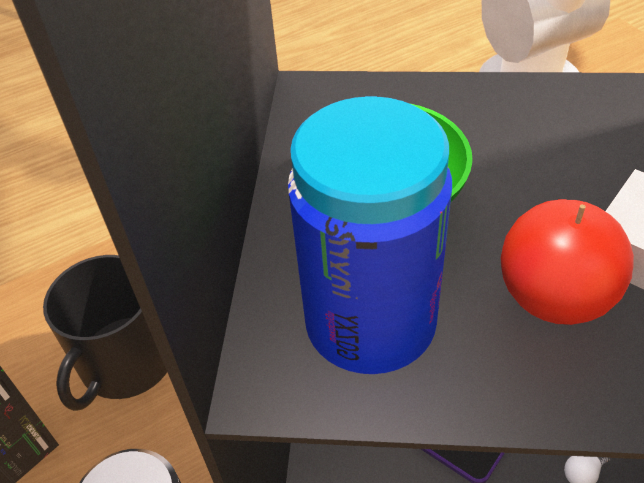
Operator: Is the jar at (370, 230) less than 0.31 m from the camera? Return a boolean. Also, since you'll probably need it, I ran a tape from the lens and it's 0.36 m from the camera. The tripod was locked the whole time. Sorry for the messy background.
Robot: False.
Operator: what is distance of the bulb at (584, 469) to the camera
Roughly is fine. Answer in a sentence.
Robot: Measured from the camera, the bulb at (584, 469) is 0.77 m away.
